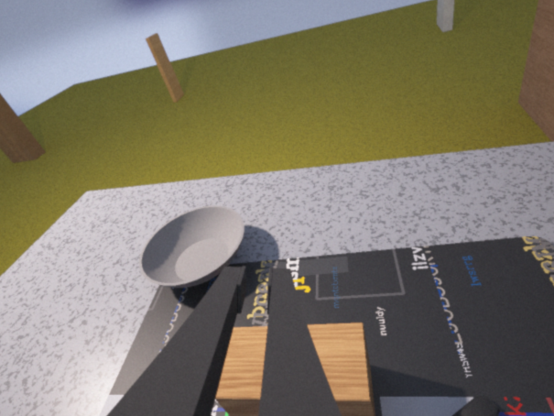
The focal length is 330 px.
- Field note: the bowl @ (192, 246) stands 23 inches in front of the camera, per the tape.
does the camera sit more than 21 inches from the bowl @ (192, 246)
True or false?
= True
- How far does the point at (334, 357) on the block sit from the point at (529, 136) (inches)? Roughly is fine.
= 87
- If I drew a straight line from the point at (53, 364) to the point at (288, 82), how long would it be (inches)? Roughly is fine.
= 145
